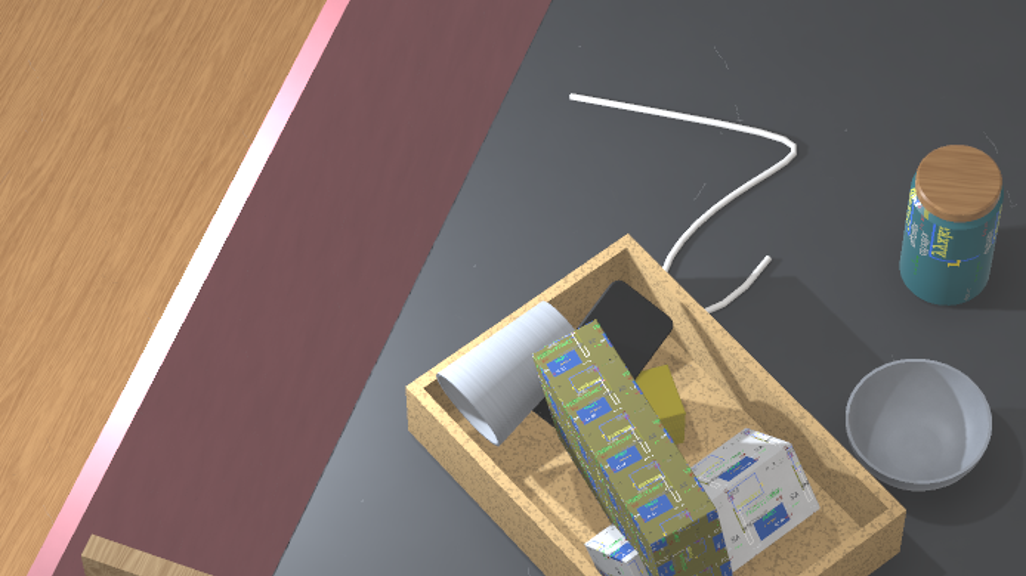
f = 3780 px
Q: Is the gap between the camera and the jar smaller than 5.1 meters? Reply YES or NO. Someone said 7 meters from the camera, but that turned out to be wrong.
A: YES
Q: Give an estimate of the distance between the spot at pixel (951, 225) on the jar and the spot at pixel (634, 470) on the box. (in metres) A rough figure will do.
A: 0.4
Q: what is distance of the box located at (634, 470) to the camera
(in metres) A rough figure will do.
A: 3.2
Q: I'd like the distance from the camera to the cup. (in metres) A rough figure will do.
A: 3.3
